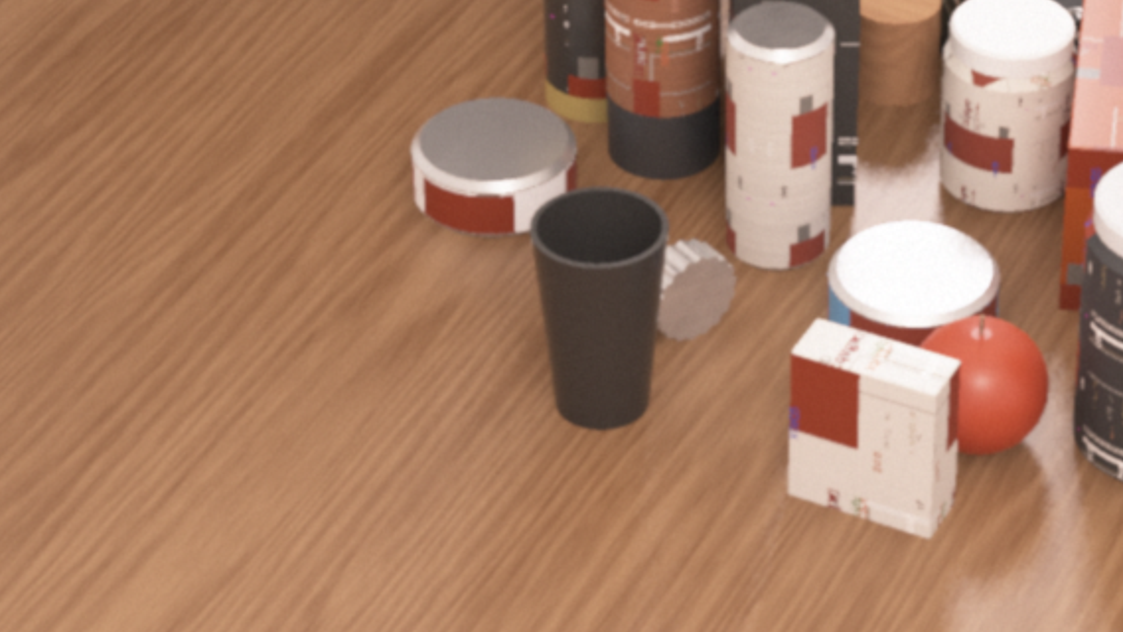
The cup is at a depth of 1.82 meters.
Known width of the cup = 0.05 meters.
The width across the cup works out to 0.05 meters.
